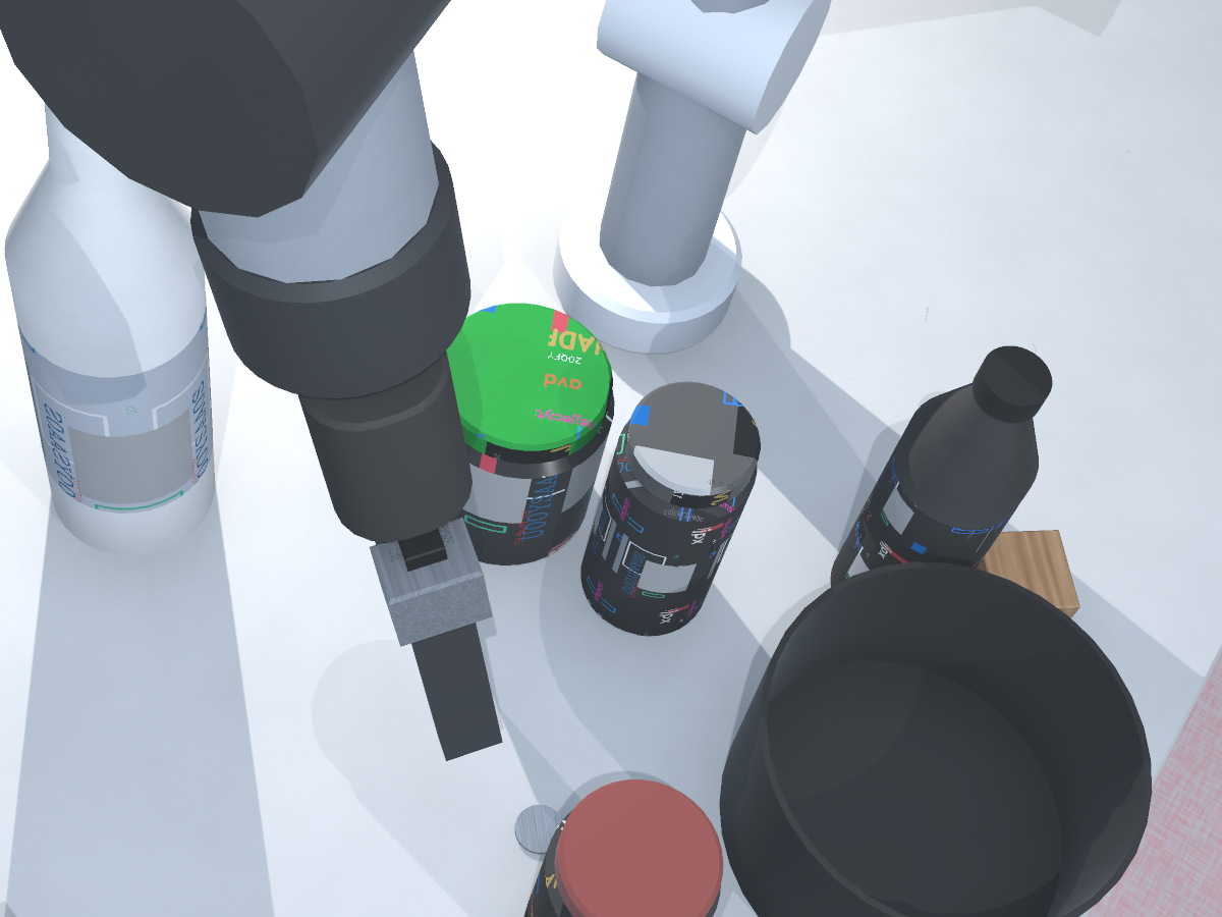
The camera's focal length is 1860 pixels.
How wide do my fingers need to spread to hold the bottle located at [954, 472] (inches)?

Roughly 2.3 inches

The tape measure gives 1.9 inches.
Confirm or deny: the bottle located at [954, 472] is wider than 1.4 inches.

Yes

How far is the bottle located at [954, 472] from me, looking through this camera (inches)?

Roughly 26.2 inches

